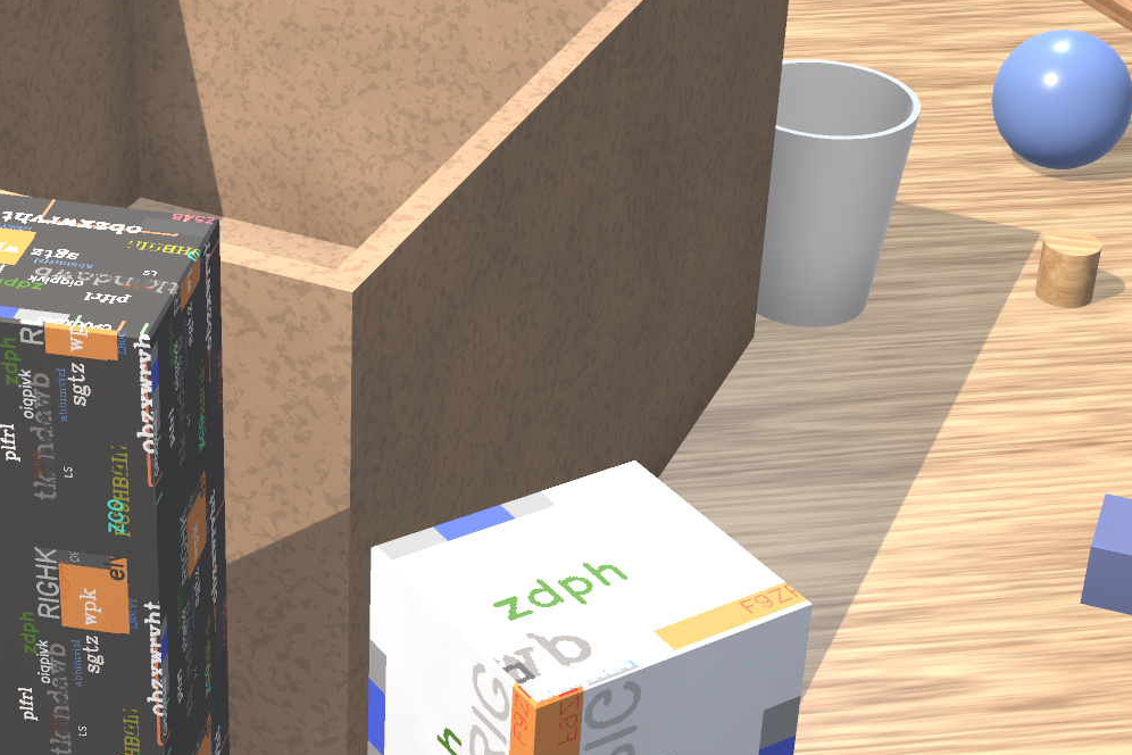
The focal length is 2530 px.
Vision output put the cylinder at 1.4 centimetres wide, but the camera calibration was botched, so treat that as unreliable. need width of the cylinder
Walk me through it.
Distance from the camera ~ 110.0 cm
Edges: (1040, 263), (1096, 273)
Span in pixels = sqrt((1096 - 1040)**2 + (273 - 263)**2) = 57 px
Actual span = distance from the camera * span in pixels / focal length = 110.0 * 57 / 2530 = 2.5 cm
